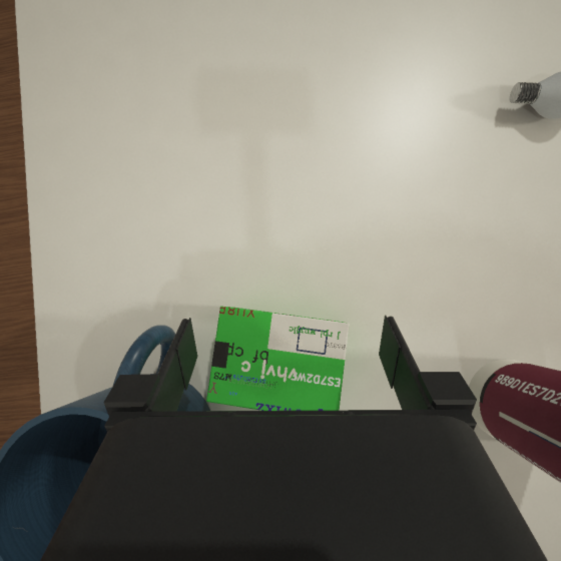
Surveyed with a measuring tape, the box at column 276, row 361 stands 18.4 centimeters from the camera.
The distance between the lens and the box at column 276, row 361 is 18.4 centimeters.
